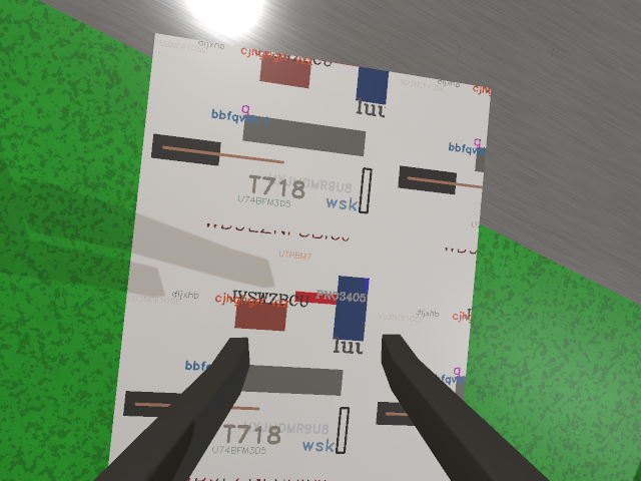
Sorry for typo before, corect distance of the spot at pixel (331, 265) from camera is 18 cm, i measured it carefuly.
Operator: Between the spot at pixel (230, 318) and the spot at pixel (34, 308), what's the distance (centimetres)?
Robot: 10.5
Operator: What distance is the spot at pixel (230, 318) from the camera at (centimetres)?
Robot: 17.4
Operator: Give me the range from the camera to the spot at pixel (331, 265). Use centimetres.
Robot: 18
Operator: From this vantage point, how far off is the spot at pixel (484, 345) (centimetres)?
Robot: 19
